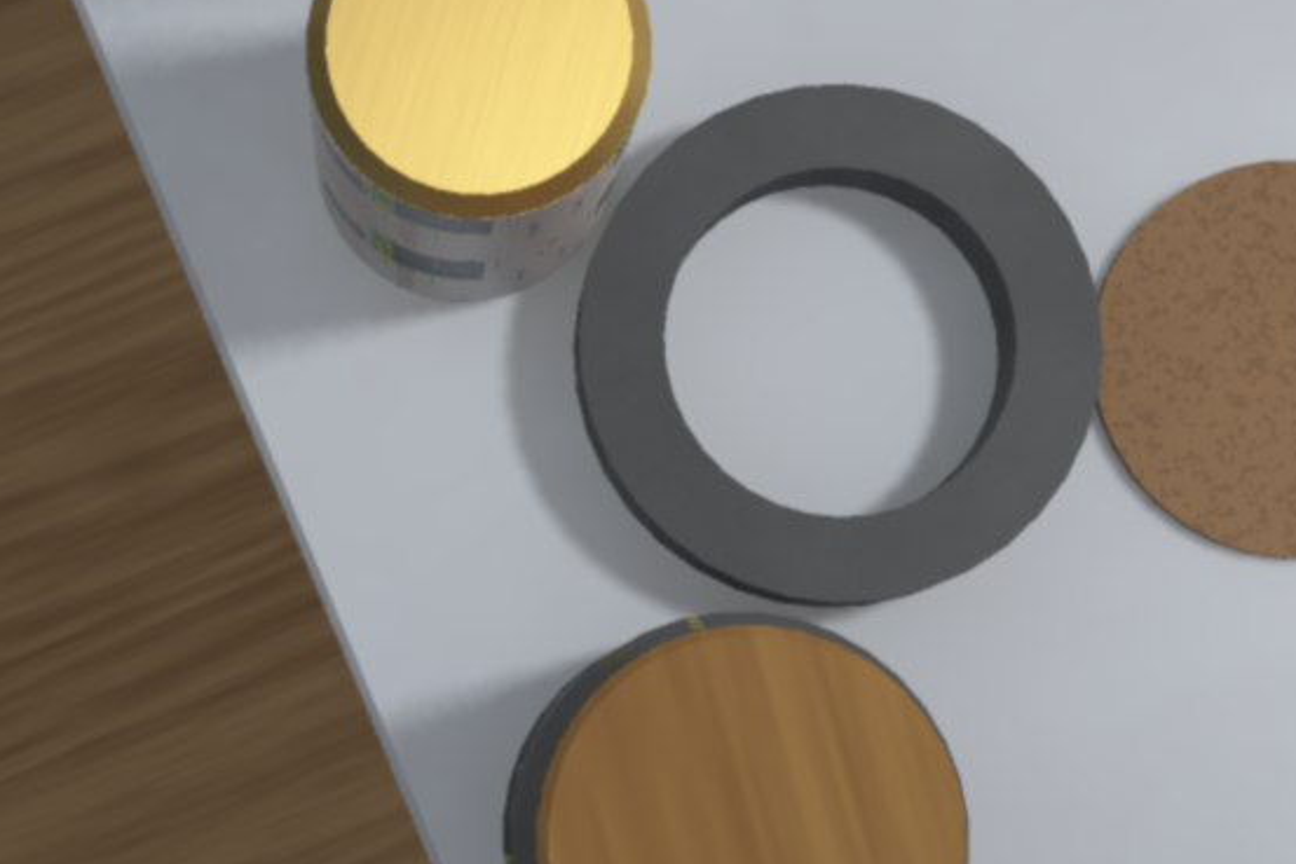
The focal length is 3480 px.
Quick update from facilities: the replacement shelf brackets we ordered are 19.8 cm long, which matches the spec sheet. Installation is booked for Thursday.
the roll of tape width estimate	11.2 cm
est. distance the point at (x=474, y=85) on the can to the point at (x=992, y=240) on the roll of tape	15.1 cm
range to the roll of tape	75.2 cm
